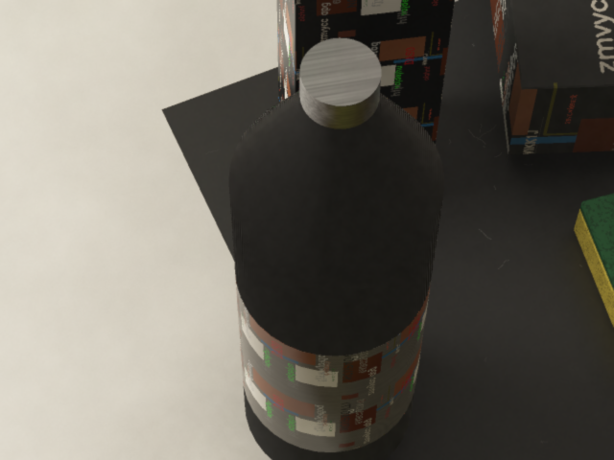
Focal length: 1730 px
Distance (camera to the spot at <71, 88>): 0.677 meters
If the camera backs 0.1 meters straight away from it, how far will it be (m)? That comes to 0.777 meters.
